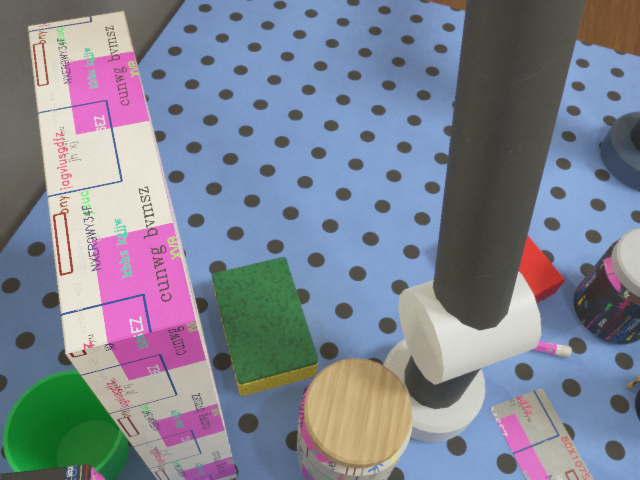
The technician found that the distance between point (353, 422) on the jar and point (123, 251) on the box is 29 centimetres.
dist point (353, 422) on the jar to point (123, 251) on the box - 29 centimetres
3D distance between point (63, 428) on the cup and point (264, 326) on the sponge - 24 centimetres
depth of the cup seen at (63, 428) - 70 centimetres
